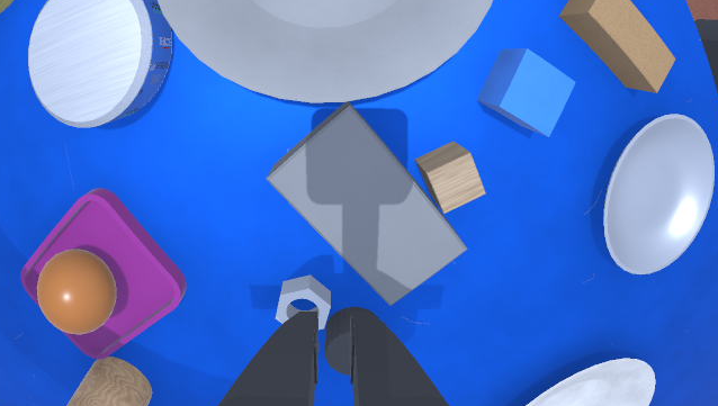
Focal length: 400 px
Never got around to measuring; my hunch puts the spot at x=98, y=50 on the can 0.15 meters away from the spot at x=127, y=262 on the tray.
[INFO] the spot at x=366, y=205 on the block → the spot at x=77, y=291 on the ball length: 0.18 meters.
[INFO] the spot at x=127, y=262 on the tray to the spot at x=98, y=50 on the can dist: 0.14 meters.
